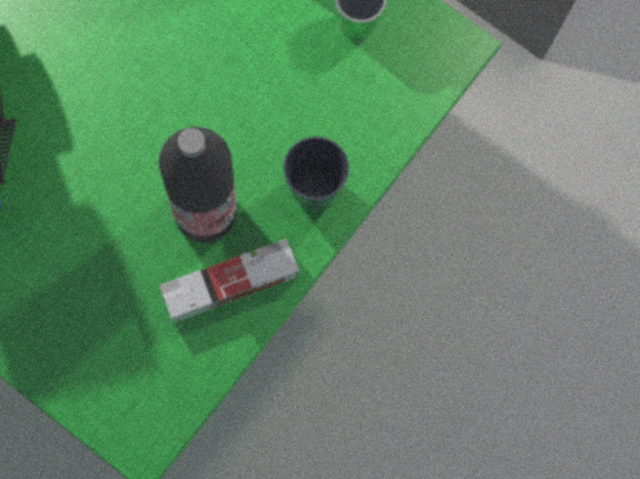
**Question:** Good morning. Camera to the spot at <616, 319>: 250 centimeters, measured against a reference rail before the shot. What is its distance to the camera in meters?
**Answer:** 2.5 metres

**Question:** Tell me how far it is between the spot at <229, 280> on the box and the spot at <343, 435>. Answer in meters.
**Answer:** About 0.83 metres

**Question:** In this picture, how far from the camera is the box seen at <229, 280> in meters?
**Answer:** About 1.68 metres

